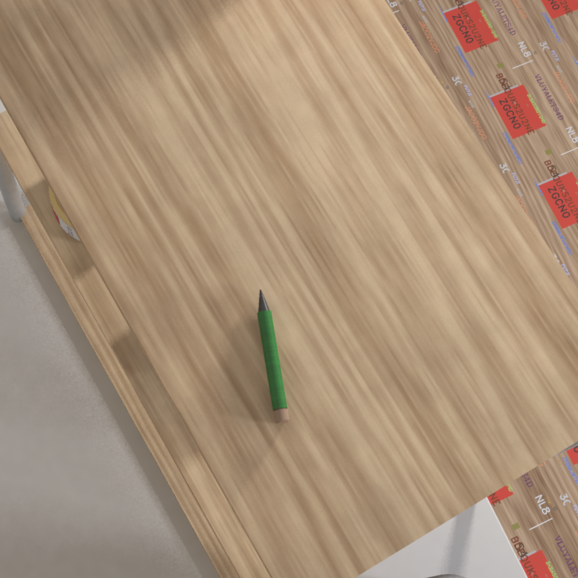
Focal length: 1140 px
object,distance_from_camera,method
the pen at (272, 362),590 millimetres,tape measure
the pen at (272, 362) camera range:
590 millimetres.
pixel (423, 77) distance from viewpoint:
656 millimetres.
